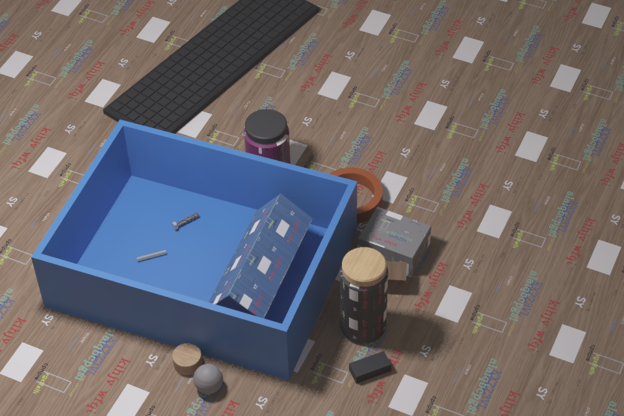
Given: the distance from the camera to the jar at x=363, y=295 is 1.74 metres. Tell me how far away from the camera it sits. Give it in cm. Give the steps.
Depth ≈ 174.0 cm (from the question)
No estimate is needed, so the answer is 174.0 cm.
